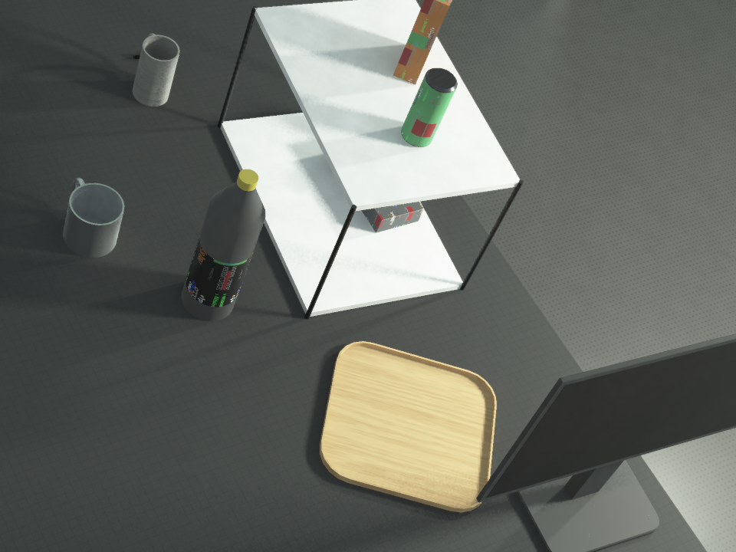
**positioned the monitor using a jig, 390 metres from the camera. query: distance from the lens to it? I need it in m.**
About 2.11 metres, going by the photo. Is 390 metres a typo?

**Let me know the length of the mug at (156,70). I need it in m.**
0.13 metres or so.

